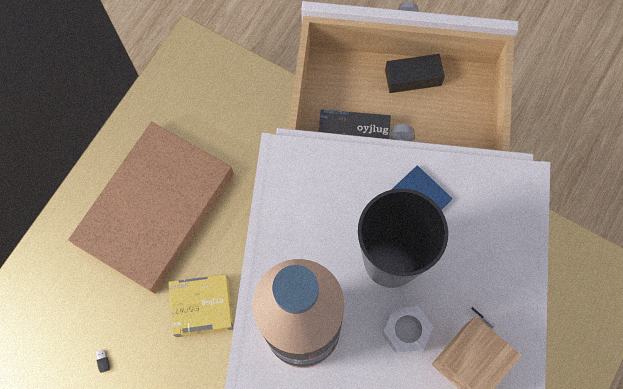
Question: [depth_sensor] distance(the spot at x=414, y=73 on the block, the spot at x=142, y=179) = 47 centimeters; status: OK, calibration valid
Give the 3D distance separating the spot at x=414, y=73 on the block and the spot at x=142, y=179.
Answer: 47 centimeters

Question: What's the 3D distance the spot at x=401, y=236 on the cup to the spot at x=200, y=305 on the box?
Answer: 49.3 centimeters

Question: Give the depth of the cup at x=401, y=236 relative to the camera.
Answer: 70.7 centimeters

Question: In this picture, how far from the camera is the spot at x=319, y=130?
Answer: 90.3 centimeters

